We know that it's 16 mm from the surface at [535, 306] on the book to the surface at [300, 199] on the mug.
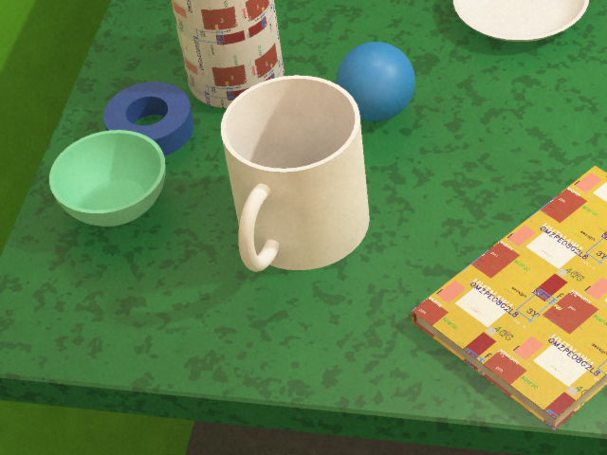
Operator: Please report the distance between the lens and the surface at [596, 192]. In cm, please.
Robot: Maybe 100.1 centimeters.
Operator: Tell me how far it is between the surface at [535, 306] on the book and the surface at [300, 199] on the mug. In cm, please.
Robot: That 16 mm doesn't fit this picture. I'd estimate 16.5 centimeters.
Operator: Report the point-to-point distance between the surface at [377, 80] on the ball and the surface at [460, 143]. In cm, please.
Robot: About 7.7 centimeters apart.
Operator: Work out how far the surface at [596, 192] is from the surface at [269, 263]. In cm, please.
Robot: It comes to 22.8 centimeters.
